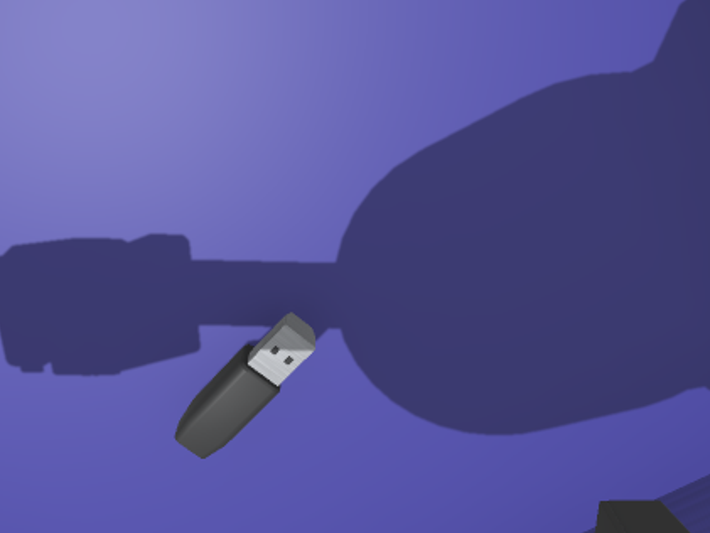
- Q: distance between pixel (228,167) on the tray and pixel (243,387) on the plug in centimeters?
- 4.4 centimeters
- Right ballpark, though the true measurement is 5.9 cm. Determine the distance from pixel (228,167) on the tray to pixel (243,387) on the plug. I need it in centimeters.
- 5.9 centimeters
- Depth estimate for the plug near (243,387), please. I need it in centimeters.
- 22.4 centimeters
